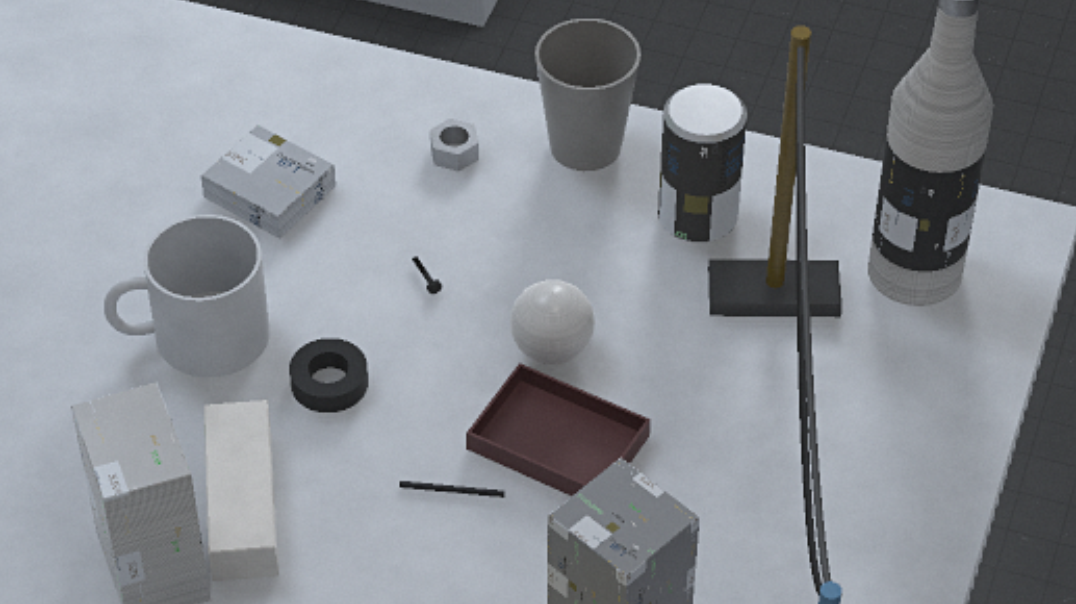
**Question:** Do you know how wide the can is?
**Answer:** 6 cm

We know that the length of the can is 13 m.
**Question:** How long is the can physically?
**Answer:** I think there's been a mix-up: it looks like 13 cm, not 13 m.

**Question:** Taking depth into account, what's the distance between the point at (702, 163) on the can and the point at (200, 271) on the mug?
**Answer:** 41 cm

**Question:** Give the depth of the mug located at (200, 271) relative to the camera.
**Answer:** 215 cm

